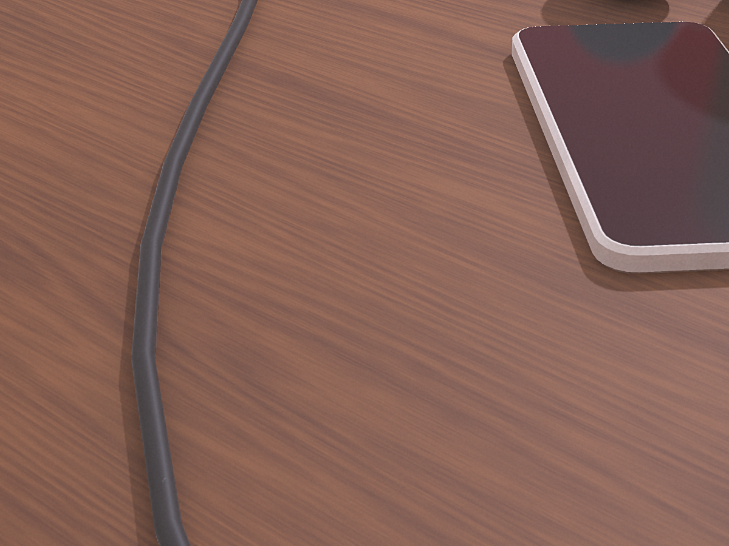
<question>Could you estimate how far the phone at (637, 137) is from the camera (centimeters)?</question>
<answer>36.2 cm</answer>
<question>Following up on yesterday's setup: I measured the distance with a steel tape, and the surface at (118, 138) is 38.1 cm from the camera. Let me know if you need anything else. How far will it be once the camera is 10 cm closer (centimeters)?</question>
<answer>28.1 cm</answer>
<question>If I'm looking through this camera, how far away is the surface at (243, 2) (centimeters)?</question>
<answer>45.8 cm</answer>
